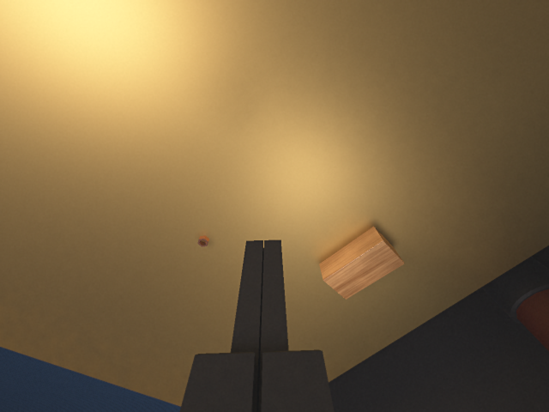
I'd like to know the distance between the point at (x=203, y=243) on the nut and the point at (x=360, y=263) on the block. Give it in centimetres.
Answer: Roughly 20.5 cm.
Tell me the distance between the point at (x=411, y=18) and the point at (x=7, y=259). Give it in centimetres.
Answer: Around 56.1 cm, point to point.
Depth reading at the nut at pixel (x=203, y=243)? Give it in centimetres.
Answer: Looks like 33.3 cm.
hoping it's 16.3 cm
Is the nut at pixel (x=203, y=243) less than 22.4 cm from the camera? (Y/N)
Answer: N
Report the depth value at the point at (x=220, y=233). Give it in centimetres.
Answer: Estimated at 32.8 cm.
